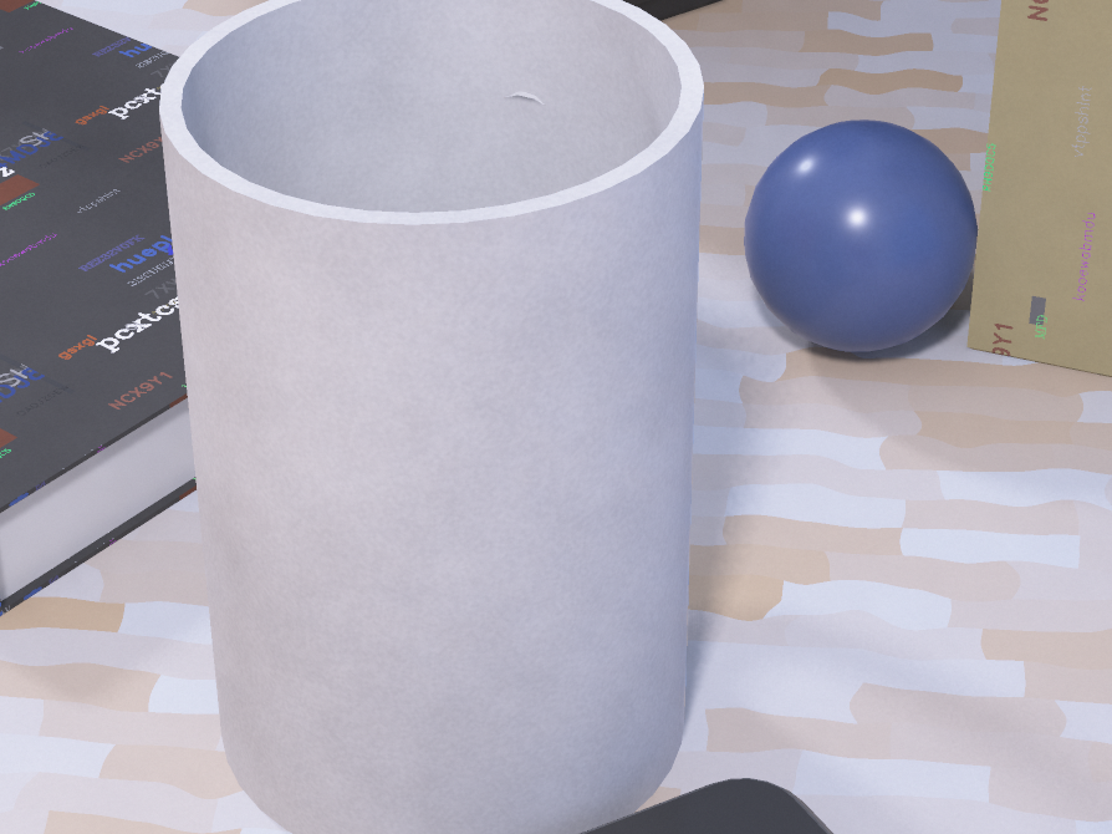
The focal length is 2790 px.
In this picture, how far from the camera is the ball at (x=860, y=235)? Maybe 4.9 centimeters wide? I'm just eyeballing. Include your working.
Physical span ≈ 4.2 cm
Edges: (744, 235), (977, 235)
Span in pixels = 977 - 744 = 233 px
Depth = focal length × physical span / span in pixels = 2790 × 4.2 / 233 = 50.3 cm
